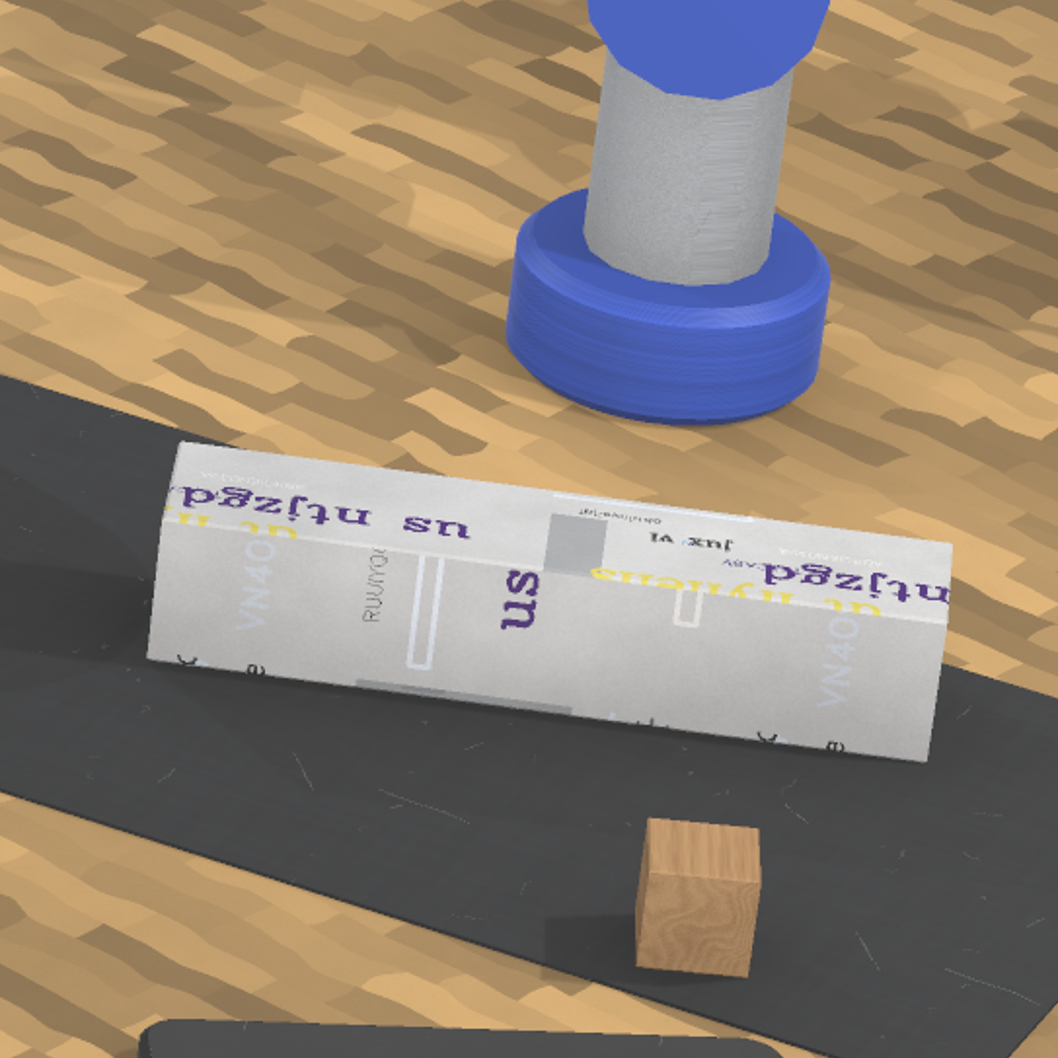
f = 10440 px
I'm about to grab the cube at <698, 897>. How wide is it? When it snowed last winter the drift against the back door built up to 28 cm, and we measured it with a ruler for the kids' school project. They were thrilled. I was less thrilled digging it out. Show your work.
Distance from the camera ~ 250.5 cm
Opposite edges: (637, 891), (757, 903)
Size in the image = sqrt((757 - 637)**2 + (903 - 891)**2) = 121 px
True size = distance from the camera * size in the image / focal length = 250.5 * 121 / 10440 = 2.9 cm
